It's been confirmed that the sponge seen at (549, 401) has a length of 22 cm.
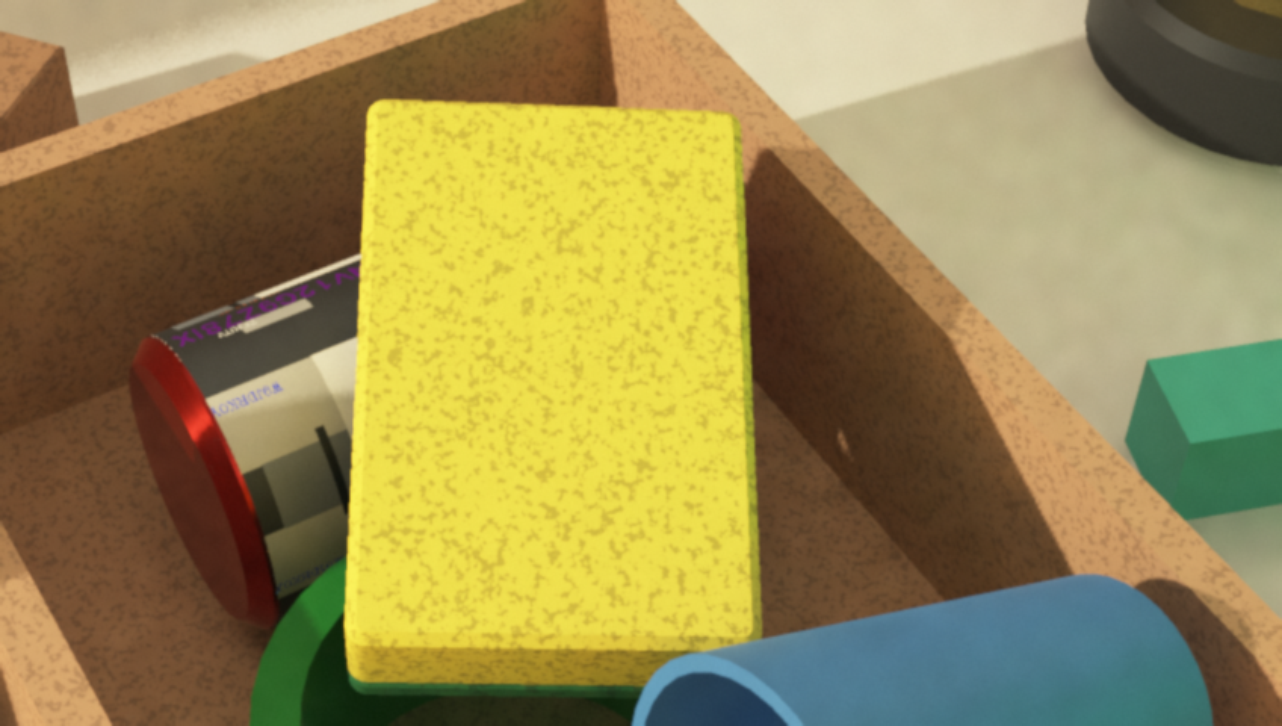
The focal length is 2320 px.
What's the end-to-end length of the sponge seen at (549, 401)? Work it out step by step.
Physical span = 22.0 cm (from the question)
There's nothing to calculate: the length is 22.0 cm.
